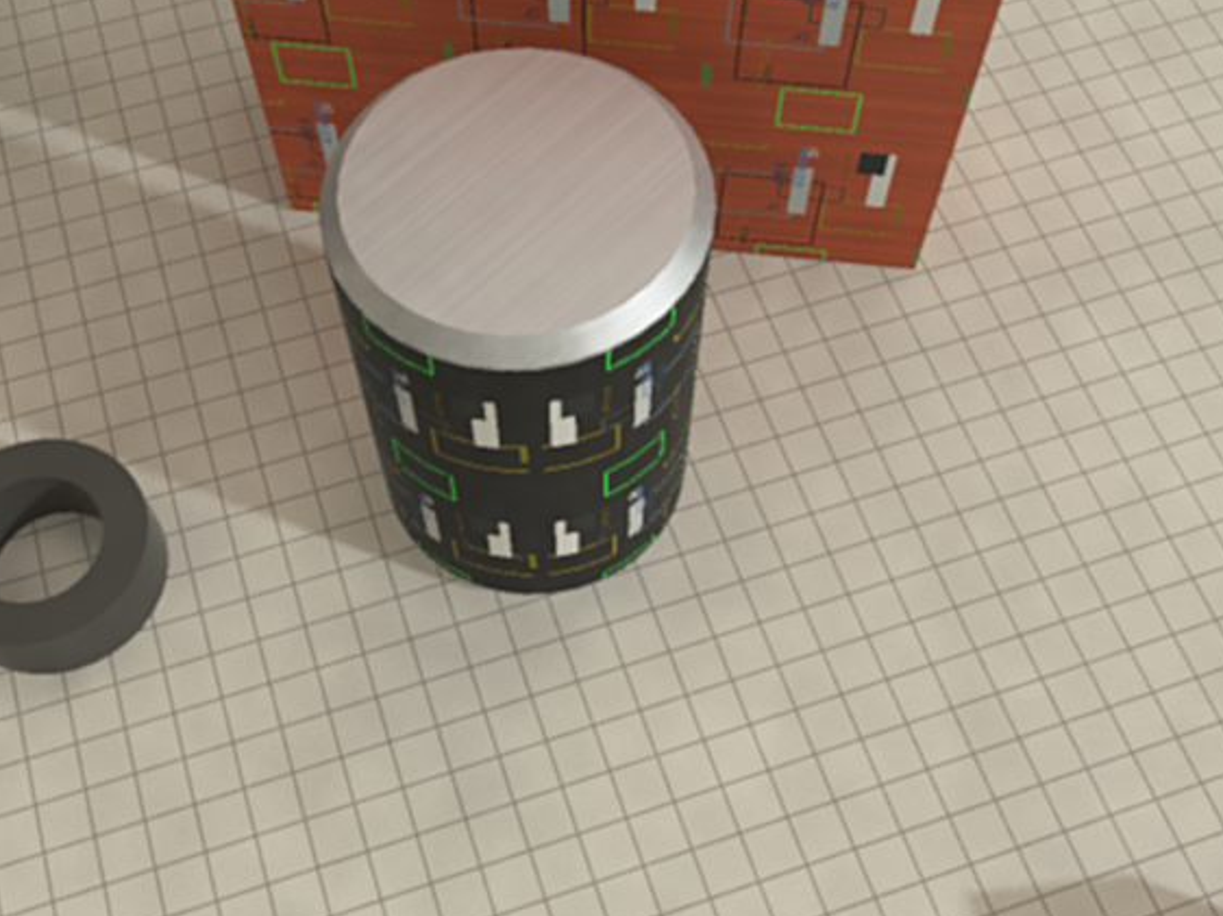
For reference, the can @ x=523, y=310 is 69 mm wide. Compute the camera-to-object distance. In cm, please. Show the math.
Physical size ≈ 6.9 cm (as stated)
Opposite edges: (339, 300), (700, 341)
Size in the image = √((700 − 339)² + (341 − 300)²) = 363 px
Focal length ≈ 1520 px
Depth = focal length × physical size / size in the image = 1520 × 6.9 / 363 = 28.9 cm
